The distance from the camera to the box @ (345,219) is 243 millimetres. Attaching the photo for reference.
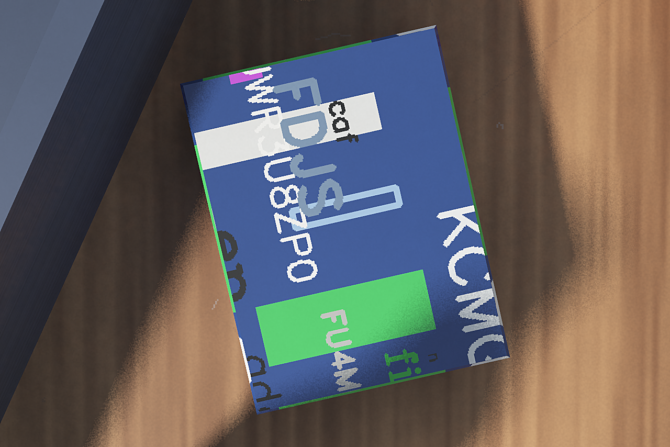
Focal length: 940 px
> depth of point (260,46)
About 268 millimetres
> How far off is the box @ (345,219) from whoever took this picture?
243 millimetres
